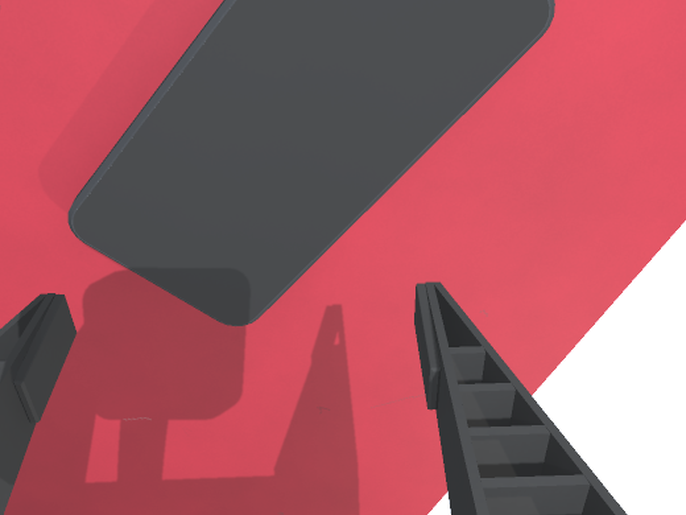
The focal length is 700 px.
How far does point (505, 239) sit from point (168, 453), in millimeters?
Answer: 159 mm.
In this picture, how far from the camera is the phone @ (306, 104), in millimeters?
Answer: 193 mm.
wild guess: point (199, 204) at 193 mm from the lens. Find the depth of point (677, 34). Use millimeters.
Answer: 194 mm.
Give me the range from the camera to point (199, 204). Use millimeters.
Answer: 210 mm.
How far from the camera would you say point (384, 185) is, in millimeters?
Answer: 209 mm.
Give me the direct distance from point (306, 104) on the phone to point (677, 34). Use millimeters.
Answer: 106 mm.
